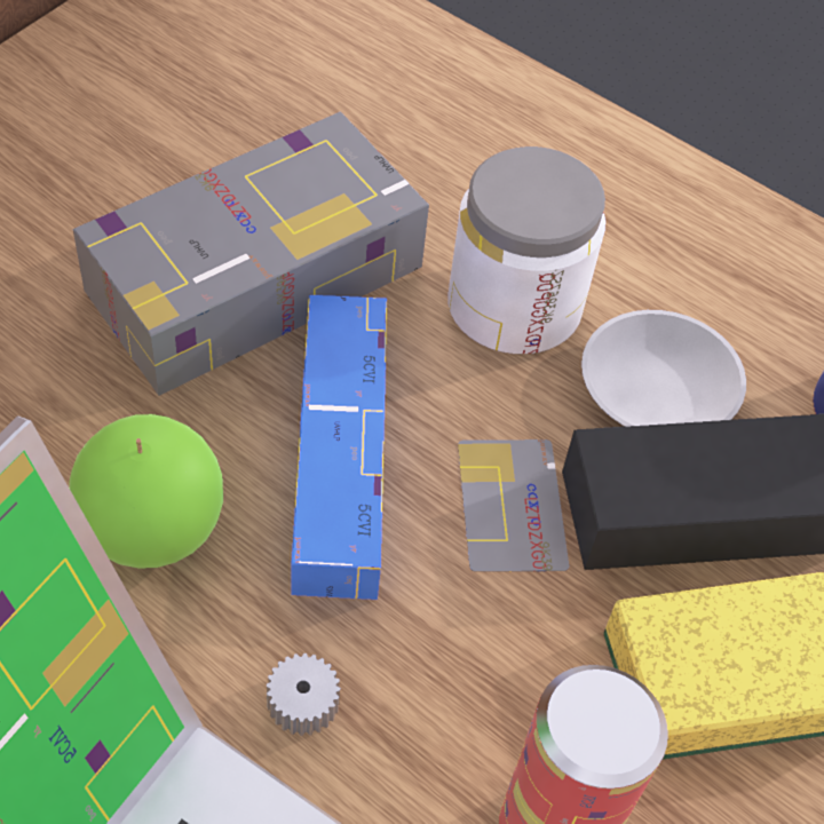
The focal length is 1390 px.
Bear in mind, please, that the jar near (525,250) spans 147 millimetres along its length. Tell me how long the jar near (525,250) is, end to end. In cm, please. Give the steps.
Physical size ≈ 14.7 cm (given)
There's nothing to calculate: the length is 14.7 cm.
